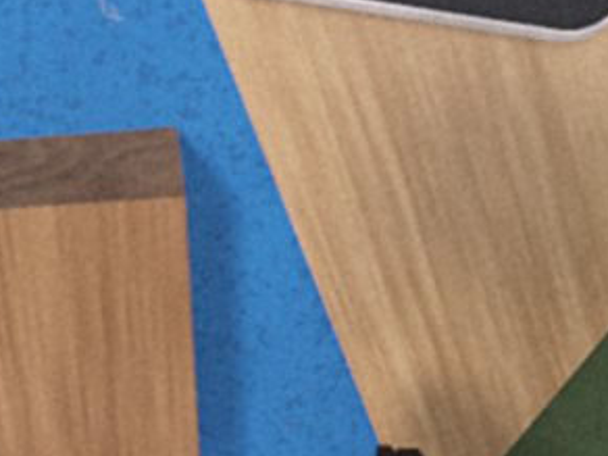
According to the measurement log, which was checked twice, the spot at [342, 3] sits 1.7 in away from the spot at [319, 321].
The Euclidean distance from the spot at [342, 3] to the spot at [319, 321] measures 1.7 in.
